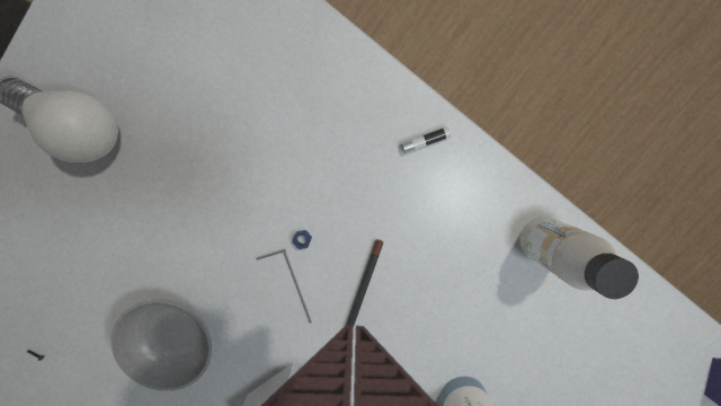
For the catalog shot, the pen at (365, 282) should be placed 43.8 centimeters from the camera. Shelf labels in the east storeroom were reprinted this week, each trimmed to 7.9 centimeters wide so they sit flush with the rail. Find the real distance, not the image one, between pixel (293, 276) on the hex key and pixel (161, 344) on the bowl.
The distance from pixel (293, 276) on the hex key to pixel (161, 344) on the bowl is 15.6 centimeters.
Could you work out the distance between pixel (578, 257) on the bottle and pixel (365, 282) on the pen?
Straight-line distance, pixel (578, 257) on the bottle to pixel (365, 282) on the pen: 18.2 centimeters.
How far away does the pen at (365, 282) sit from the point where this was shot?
In camera coordinates, the pen at (365, 282) has a depth of 34.5 centimeters.
